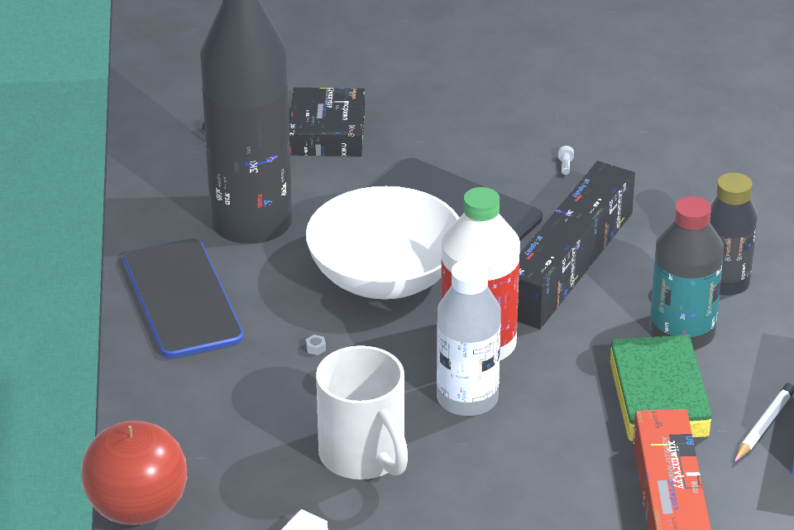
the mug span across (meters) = 0.07
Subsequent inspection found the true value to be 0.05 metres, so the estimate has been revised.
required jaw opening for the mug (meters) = 0.05
